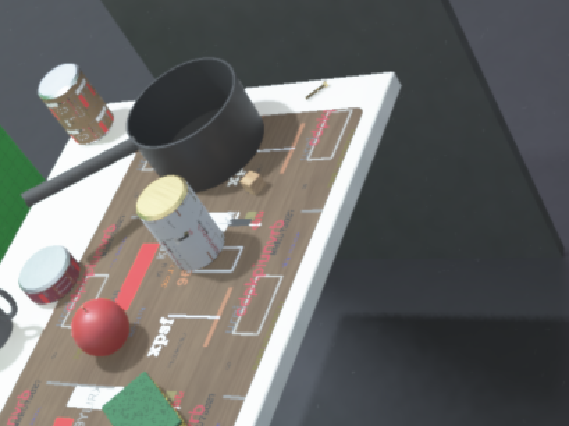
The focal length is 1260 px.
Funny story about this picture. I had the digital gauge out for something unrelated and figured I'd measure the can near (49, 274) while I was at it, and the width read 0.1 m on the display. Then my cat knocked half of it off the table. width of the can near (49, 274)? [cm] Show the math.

Real size ≈ 10.0 cm (given)
So the width is 10.0 cm.
